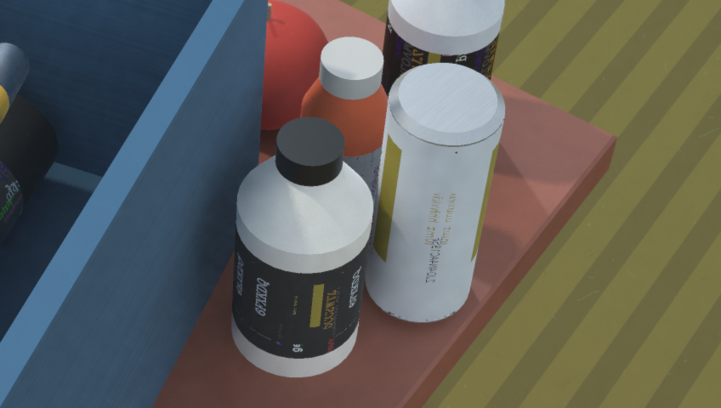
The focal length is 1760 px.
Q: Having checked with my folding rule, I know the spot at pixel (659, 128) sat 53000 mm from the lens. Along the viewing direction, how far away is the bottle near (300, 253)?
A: I'd say 778 mm.
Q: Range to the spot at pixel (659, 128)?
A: 53000 mm can't be right. It looks like about 1848 mm.
